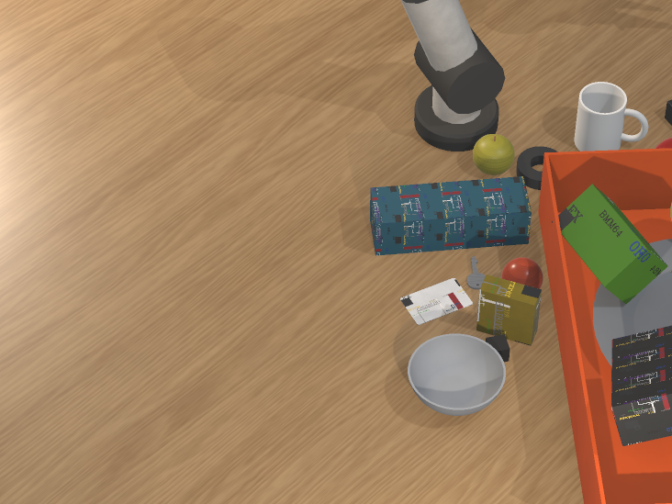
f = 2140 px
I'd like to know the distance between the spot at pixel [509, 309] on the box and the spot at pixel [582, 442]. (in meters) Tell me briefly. Close to 0.23m.
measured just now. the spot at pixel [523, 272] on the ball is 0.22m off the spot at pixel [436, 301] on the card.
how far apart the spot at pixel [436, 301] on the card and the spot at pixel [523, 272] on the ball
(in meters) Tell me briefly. 0.22m
